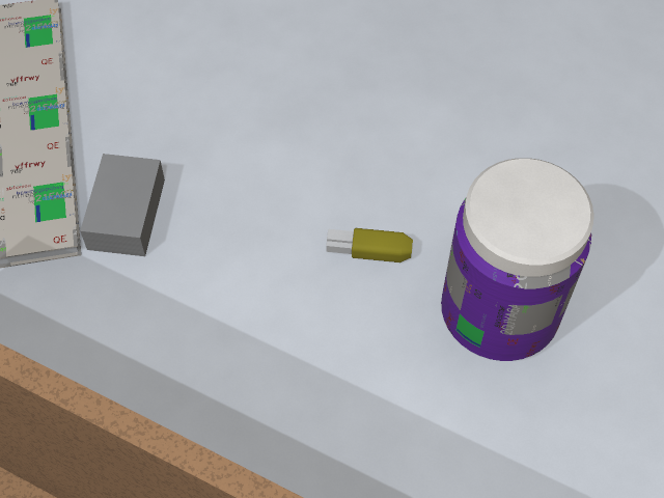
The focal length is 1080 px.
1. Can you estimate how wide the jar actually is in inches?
Approximately 2.5 inches
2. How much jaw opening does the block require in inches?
Approximately 1.5 inches
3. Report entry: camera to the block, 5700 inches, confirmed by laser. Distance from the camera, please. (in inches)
About 24.5 inches, going by the photo. Is 5700 inches a typo?
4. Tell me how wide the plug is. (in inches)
Approximately 0.7 inches
